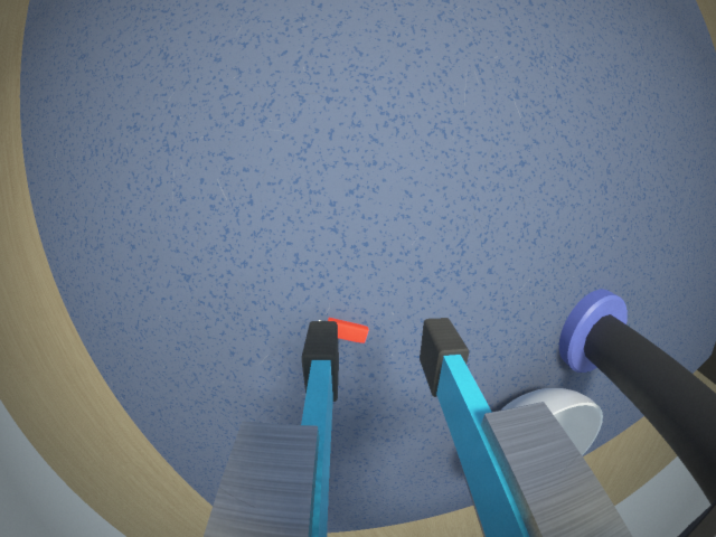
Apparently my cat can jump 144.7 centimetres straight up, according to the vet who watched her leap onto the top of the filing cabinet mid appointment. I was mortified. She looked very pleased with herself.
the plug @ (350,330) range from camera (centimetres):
22.4
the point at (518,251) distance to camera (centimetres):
21.7
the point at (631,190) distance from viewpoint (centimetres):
20
